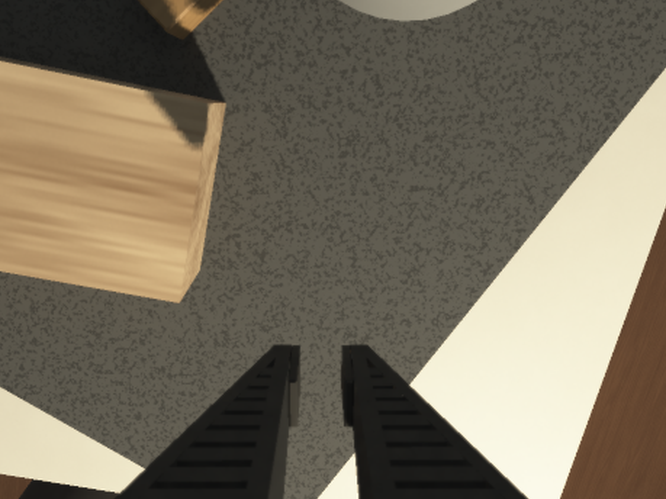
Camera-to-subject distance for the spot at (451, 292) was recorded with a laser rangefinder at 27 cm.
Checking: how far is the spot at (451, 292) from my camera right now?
From what you told me, 27 cm.
